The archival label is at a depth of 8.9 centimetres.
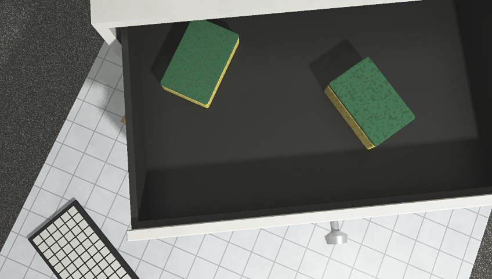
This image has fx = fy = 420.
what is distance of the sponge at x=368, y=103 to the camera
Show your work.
Physical size: about 9.7 cm
Edge pixels: (345, 71), (392, 134)
Size in pixels = sqrt((392 - 345)^2 + (134 - 71)^2) = 79 px
Depth = focal length * physical size / size in pixels = 420 * 9.7 / 79 = 51.6 cm
